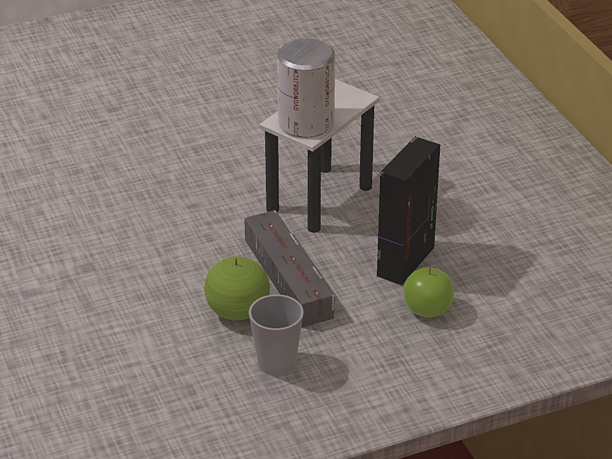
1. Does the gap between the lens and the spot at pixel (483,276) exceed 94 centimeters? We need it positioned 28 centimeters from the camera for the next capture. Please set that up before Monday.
Yes
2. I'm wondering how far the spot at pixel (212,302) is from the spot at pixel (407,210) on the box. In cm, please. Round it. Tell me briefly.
Straight line: 27 centimeters.
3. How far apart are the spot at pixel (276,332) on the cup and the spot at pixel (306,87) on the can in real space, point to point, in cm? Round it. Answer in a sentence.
That's roughly 34 centimeters.
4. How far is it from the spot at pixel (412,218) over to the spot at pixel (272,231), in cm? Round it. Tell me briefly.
approx 19 centimeters
